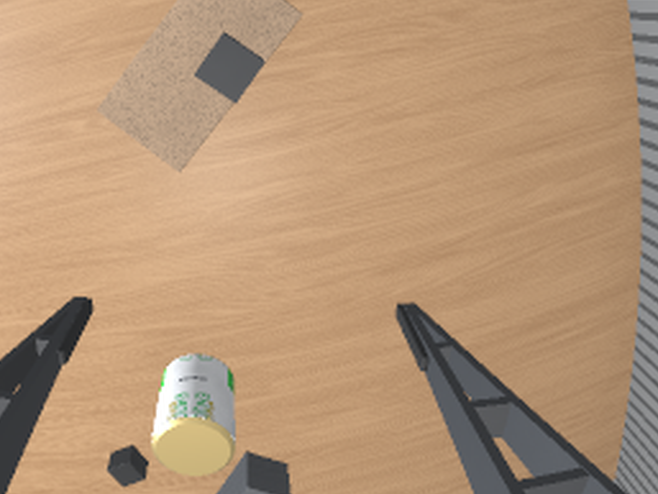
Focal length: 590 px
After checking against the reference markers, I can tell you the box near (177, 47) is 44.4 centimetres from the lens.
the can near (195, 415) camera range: 49.2 centimetres
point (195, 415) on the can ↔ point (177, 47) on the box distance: 31.3 centimetres
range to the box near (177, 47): 44.4 centimetres
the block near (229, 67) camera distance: 42.1 centimetres
